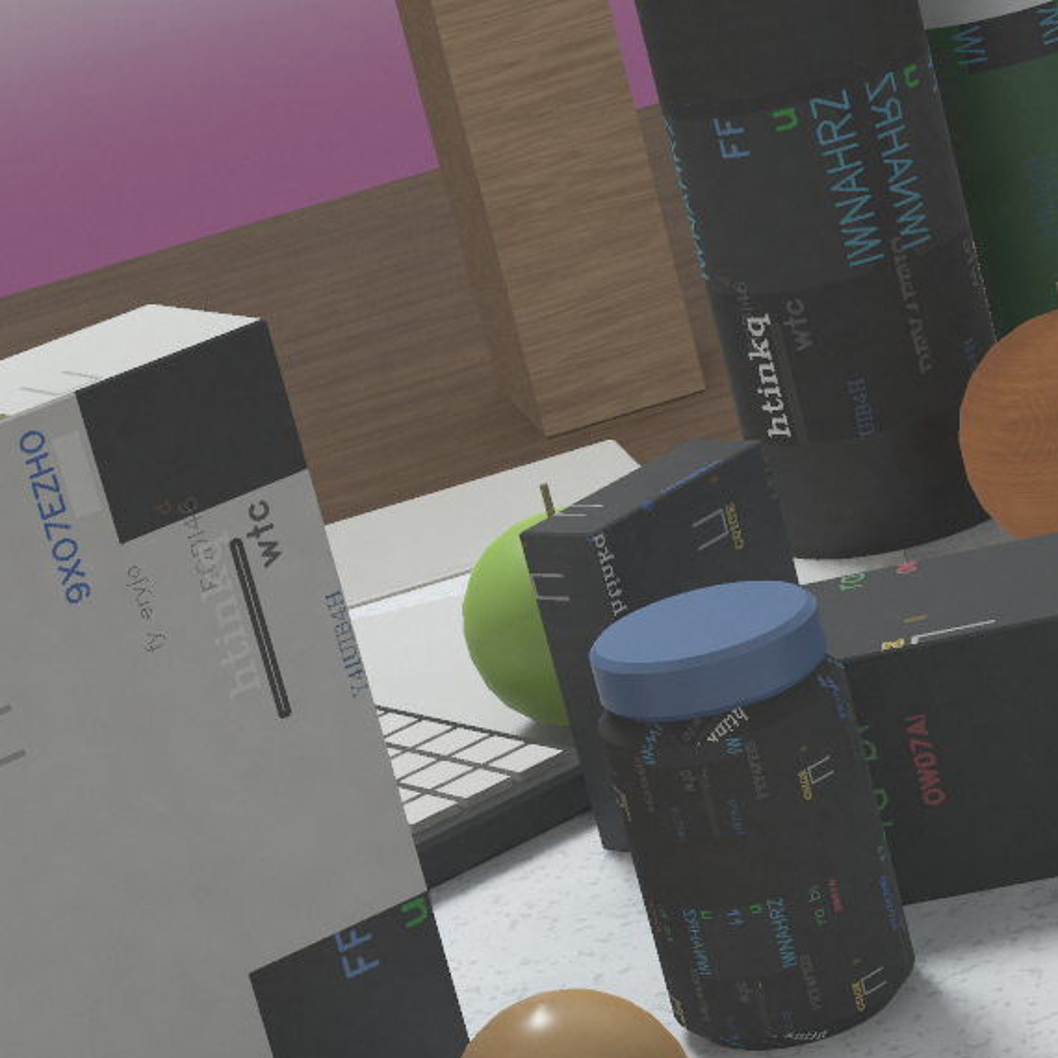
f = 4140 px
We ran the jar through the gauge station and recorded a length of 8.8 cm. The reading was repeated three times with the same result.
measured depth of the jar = 76.2 cm
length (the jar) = 8.8 cm
